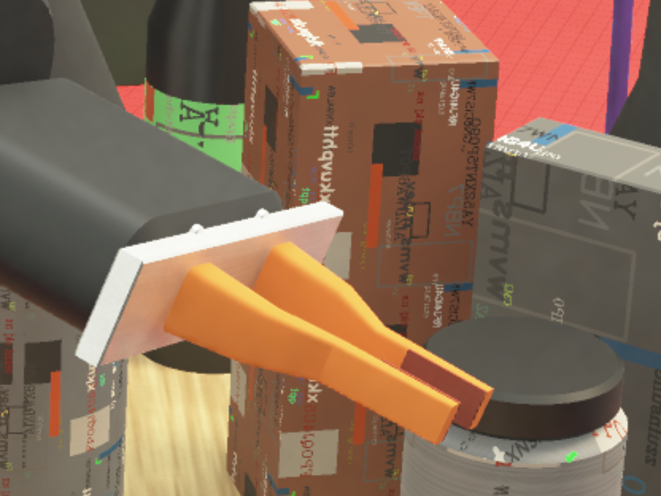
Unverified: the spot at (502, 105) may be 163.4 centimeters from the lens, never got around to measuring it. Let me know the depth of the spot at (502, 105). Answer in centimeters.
~161.4 centimeters
